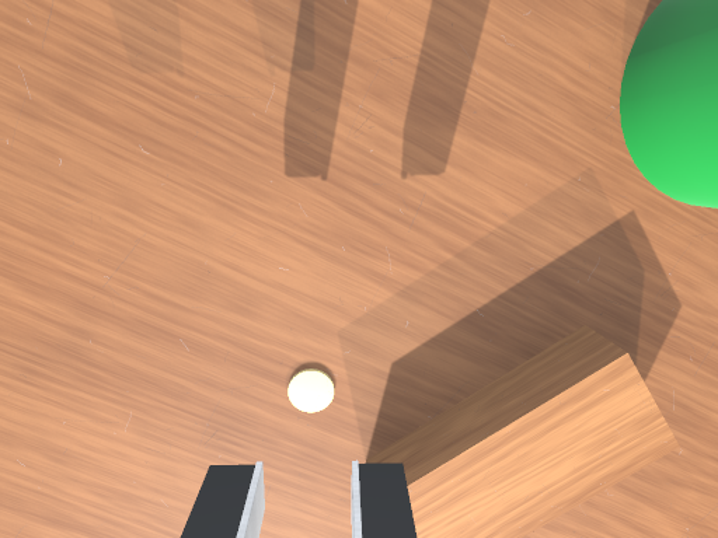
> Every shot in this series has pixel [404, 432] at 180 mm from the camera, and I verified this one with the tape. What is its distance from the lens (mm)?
180 mm.
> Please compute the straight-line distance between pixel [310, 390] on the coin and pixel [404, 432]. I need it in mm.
42 mm.
